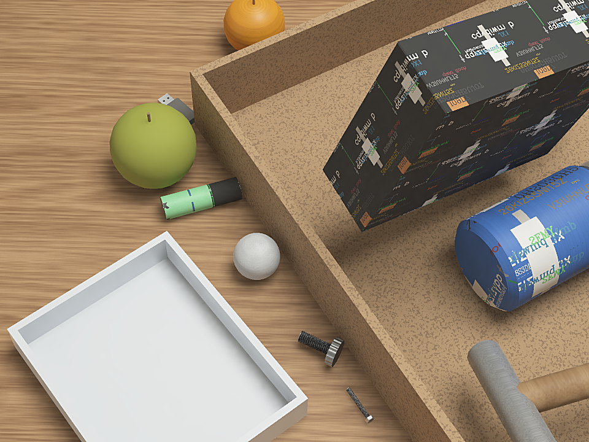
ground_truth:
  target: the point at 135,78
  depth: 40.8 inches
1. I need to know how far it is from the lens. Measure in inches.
40.8 inches.
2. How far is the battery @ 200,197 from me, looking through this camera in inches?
About 36.9 inches.
